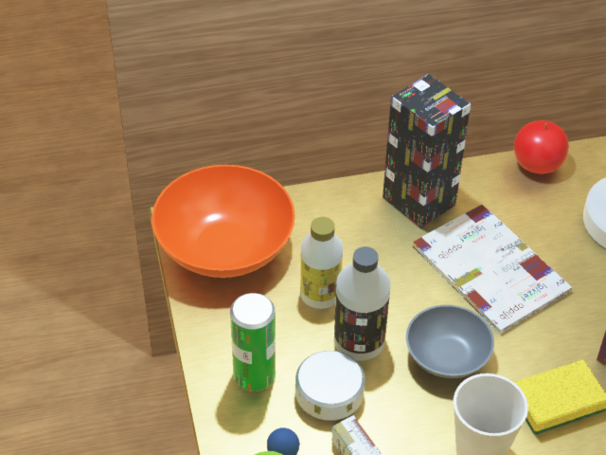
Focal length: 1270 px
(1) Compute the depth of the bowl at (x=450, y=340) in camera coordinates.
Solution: ~162 cm
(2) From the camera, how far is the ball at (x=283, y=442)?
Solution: ~148 cm
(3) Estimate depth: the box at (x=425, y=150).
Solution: ~165 cm
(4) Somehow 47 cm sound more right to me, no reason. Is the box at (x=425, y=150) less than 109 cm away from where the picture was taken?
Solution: no
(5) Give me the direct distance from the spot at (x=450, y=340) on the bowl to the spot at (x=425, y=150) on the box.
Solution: ~25 cm
